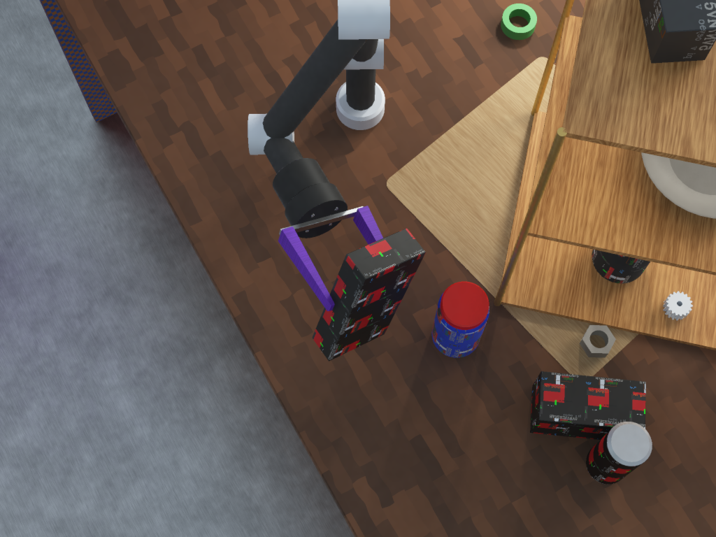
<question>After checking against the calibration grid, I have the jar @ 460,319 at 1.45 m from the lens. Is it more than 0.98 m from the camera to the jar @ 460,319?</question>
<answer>yes</answer>
